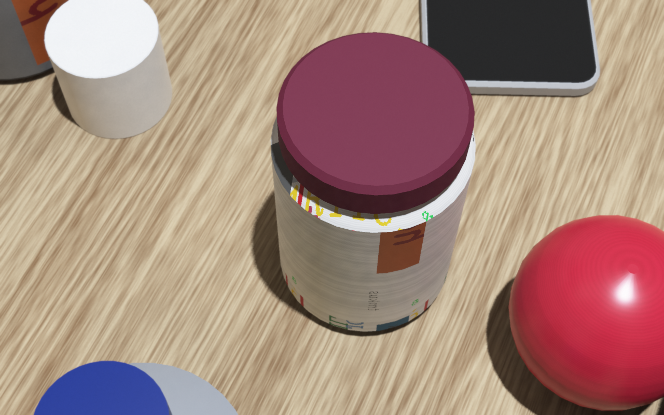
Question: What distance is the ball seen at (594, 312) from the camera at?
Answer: about 31.6 centimetres

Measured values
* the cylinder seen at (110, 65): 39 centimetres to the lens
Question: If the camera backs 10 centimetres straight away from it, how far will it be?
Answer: 49 centimetres

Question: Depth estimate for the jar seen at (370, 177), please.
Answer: about 29.4 centimetres

